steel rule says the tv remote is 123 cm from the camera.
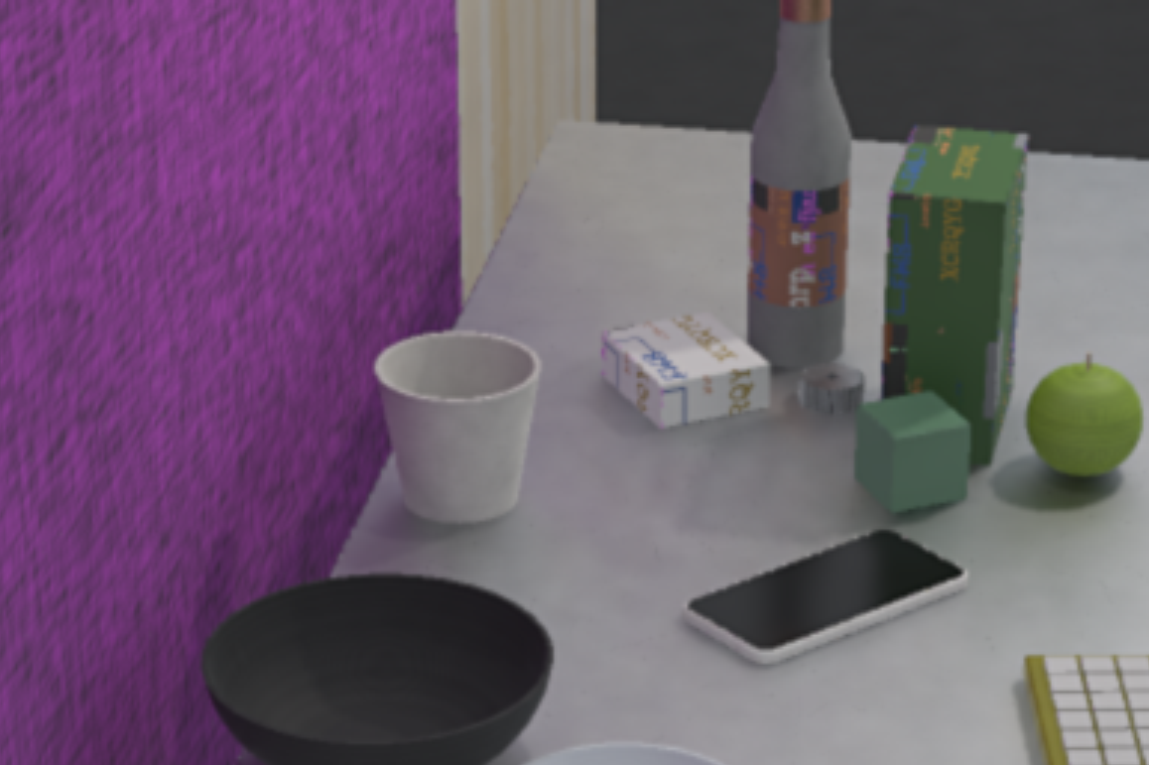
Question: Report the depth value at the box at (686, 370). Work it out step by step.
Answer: Real size ≈ 8.7 cm
Opposite edges: (613, 383), (757, 356)
Apparent size = sqrt((757 - 613)^2 + (383 - 356)^2) = 147 px
Focal length ≈ 3880 px
Distance from the camera = focal length * real size / apparent size = 3880 * 8.7 / 147 = 229.6 cm
